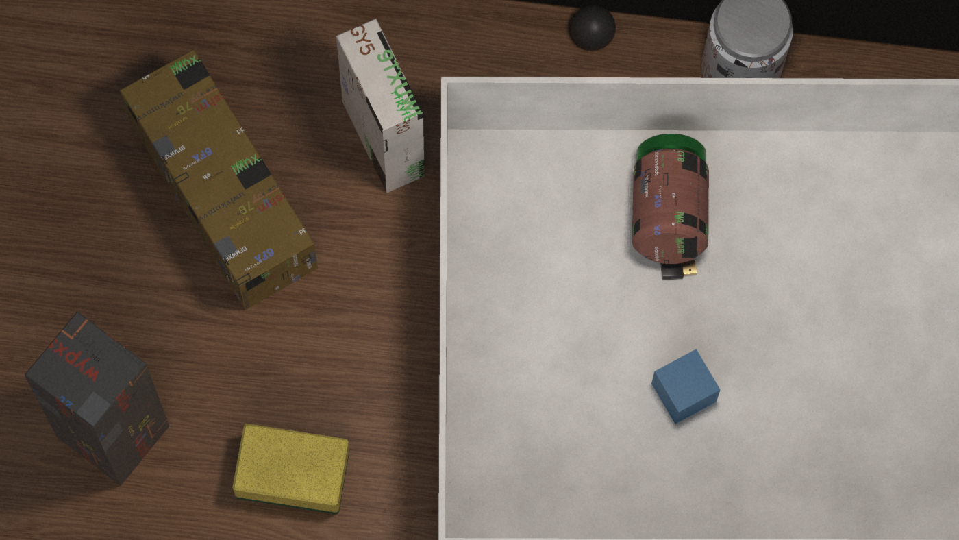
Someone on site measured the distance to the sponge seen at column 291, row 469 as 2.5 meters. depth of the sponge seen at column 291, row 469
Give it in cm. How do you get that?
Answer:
Depth = 250.0 cm, as given
There's nothing to calculate: the depth is 250.0 cm.
